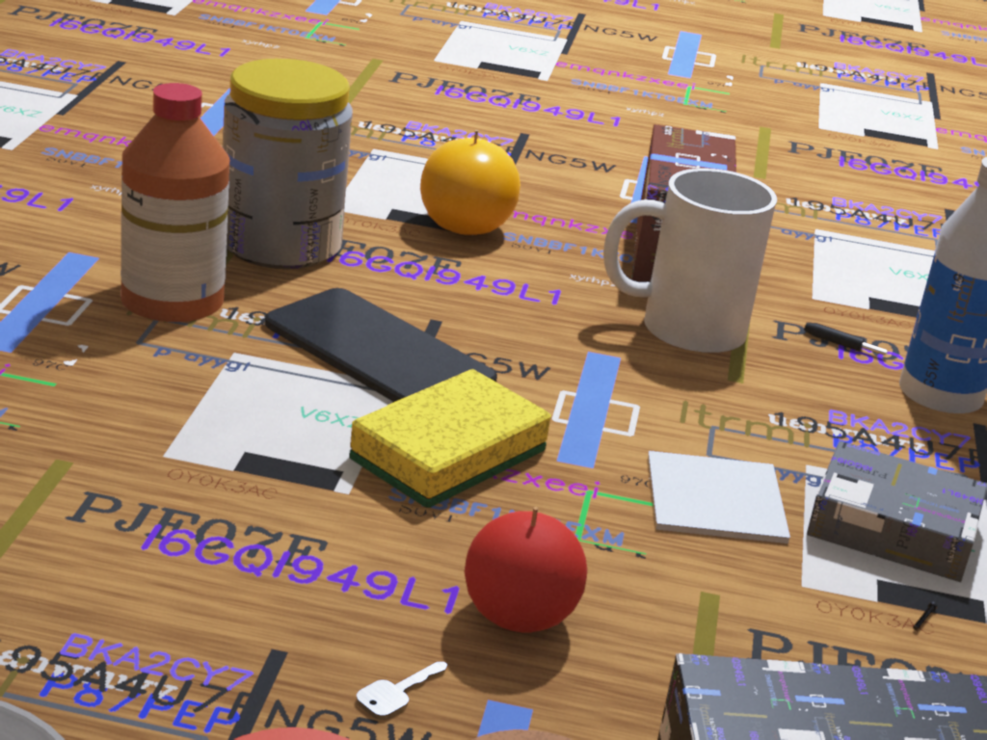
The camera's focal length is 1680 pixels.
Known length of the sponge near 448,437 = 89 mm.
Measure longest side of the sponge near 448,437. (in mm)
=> 89 mm
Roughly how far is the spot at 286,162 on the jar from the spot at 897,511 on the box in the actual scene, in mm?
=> 383 mm
